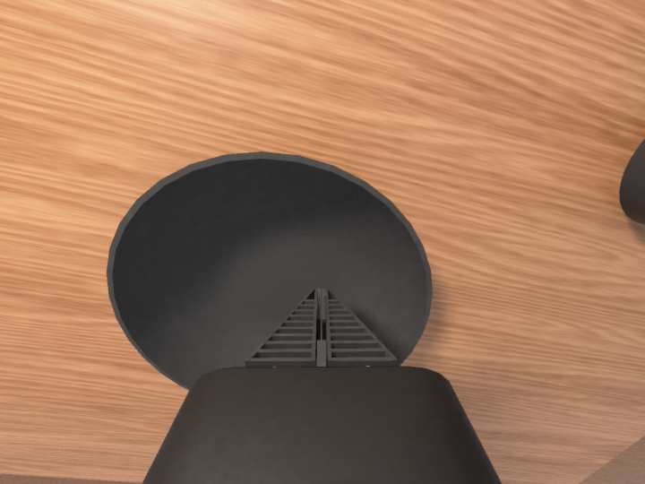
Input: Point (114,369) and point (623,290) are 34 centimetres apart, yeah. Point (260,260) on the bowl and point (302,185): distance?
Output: 5.2 centimetres
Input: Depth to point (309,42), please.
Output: 9.5 centimetres
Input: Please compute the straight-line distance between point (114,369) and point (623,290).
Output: 34 centimetres
